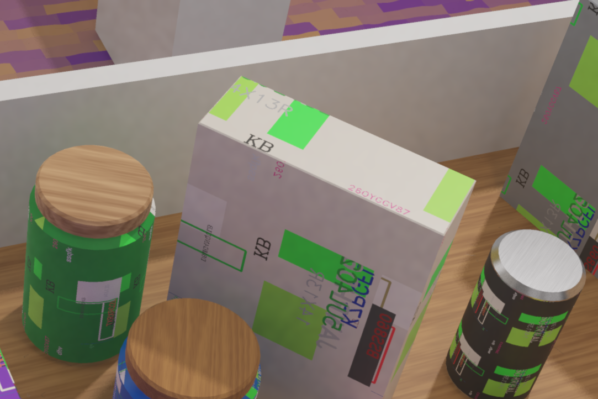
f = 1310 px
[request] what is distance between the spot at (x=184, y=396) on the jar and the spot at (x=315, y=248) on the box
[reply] roughly 12 centimeters
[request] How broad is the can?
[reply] The can: about 6.4 centimeters.
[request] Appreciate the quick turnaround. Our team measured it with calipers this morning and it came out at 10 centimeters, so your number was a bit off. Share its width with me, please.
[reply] 10 centimeters wide.
